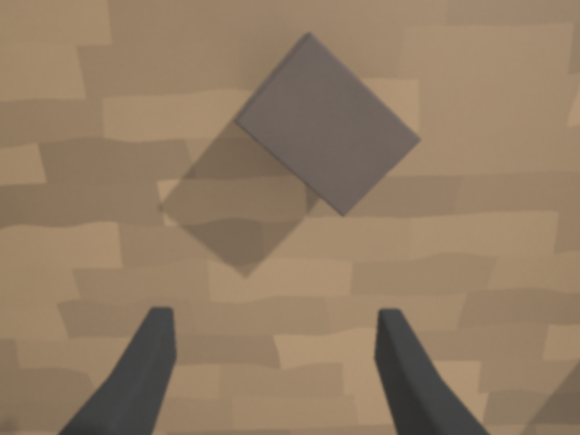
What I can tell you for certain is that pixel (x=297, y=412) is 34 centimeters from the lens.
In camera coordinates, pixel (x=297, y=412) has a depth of 34 centimeters.
